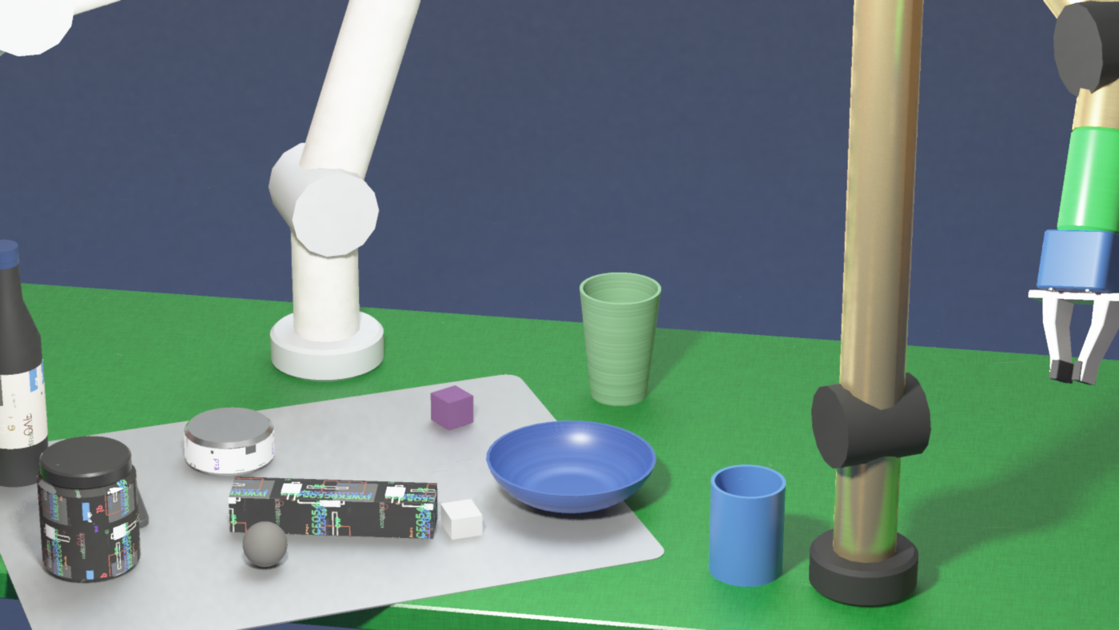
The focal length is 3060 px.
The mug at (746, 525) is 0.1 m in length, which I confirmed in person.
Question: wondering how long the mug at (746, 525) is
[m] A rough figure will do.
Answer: 0.1 m end to end.

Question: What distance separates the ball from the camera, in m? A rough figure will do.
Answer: 2.5 m.

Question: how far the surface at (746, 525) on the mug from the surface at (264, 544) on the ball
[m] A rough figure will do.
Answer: I get 0.4 m.

